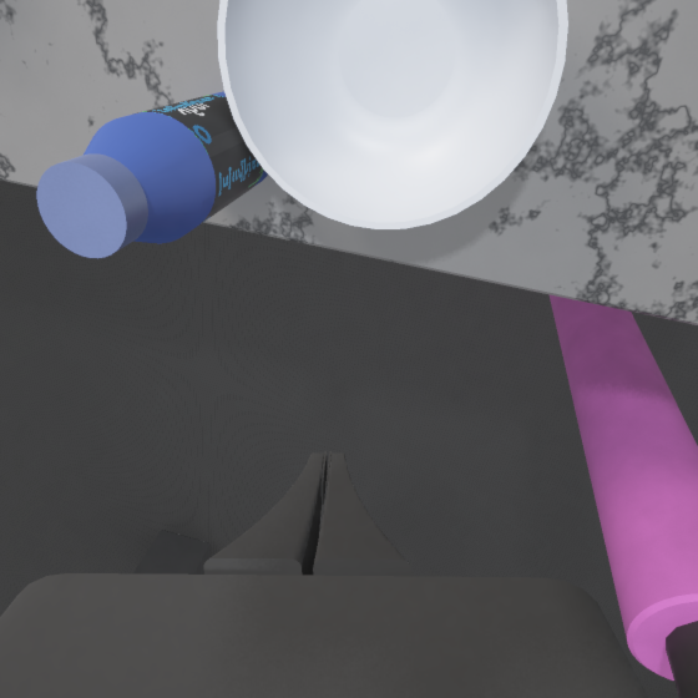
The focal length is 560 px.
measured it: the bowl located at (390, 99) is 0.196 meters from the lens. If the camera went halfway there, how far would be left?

0.098 meters.

